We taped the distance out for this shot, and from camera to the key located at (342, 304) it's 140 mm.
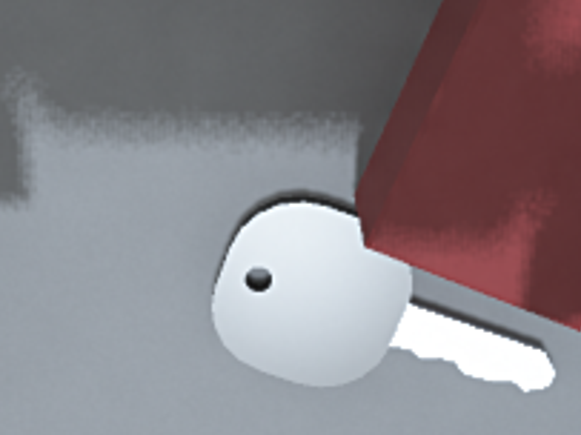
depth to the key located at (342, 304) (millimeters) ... 140
